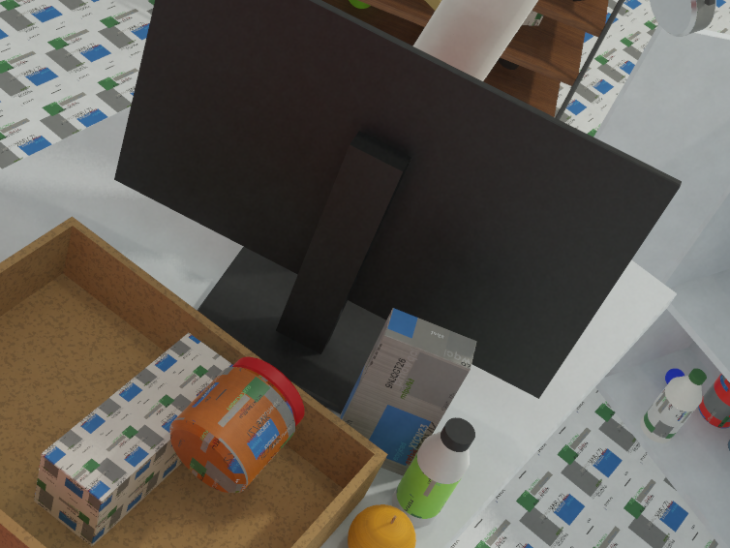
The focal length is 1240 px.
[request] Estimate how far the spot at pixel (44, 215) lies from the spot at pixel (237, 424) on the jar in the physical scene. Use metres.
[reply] Approximately 0.417 m.
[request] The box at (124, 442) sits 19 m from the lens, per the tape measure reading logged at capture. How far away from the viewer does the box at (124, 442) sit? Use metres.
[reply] I think there's been a mix-up: it looks like 1.091 m, not 19 m.
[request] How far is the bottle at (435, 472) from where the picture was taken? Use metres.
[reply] Approximately 1.16 m.
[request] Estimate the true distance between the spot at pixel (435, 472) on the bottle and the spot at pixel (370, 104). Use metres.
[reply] Approximately 0.347 m.
